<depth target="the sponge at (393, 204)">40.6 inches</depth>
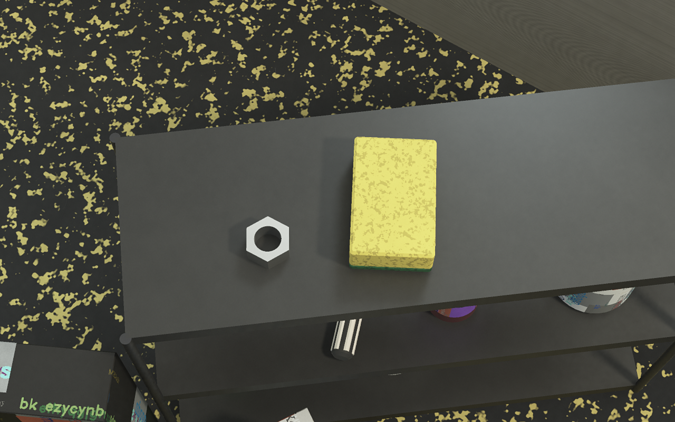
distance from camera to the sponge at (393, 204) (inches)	40.6
